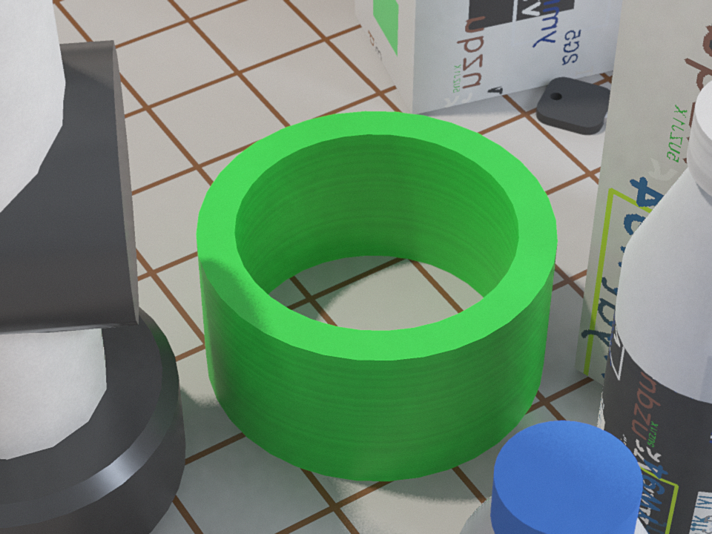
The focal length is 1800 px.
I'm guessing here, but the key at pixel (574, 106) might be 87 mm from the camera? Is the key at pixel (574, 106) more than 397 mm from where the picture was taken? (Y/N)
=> Y
